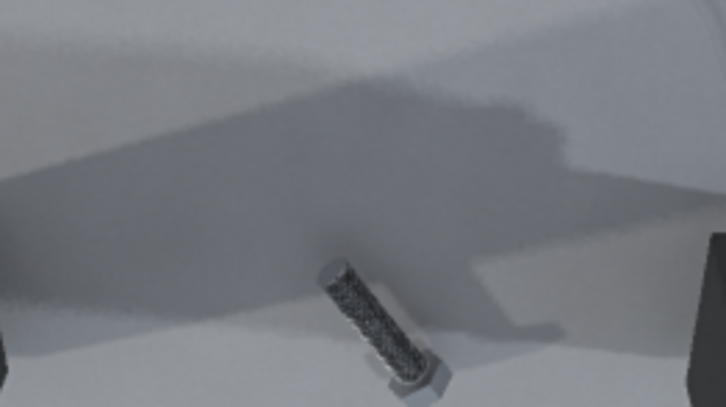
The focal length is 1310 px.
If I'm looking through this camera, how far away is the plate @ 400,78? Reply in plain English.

The depth is 5.1 in.

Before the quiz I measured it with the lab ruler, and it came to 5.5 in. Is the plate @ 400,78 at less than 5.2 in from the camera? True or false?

false

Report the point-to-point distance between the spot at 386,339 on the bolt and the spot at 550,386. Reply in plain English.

I get 0.9 in.

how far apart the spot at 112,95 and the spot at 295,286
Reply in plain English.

I get 1.3 in.

